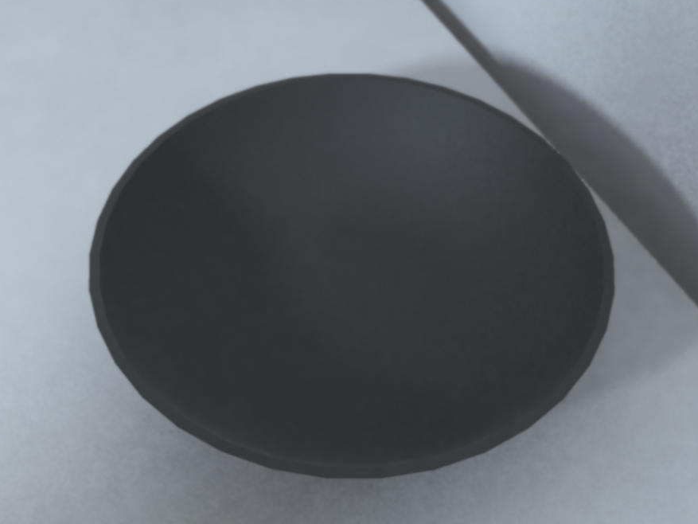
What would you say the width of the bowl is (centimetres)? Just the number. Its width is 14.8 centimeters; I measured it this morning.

14.8

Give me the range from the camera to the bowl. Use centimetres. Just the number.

29.8

